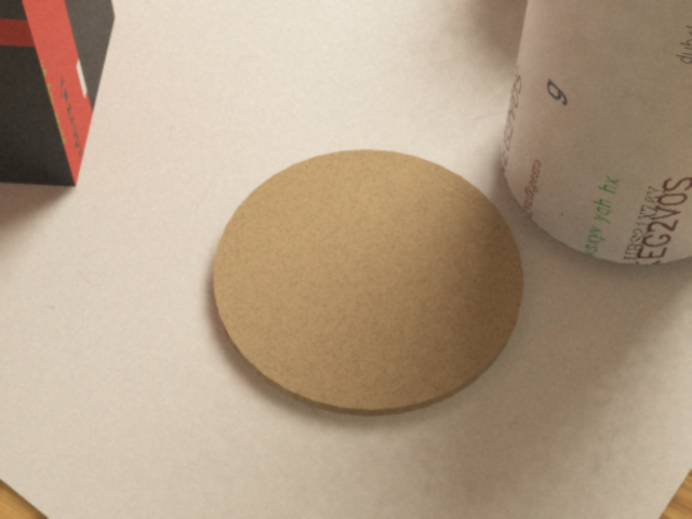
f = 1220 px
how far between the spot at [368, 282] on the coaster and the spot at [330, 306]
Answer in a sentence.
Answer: The spot at [368, 282] on the coaster and the spot at [330, 306] are 13 mm apart.
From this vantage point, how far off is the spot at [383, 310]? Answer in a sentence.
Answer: The spot at [383, 310] has a depth from the camera of 335 mm.
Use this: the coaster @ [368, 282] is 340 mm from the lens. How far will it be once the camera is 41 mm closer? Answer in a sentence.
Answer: Going by the figure you gave, it's 299 mm.
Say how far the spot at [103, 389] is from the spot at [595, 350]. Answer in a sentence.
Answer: Going straight from the spot at [103, 389] to the spot at [595, 350] covers 134 mm.
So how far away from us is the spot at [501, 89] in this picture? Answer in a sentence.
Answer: The depth at the spot at [501, 89] is 386 mm.
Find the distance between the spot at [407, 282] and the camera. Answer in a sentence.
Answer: The spot at [407, 282] is at a depth of 340 mm.
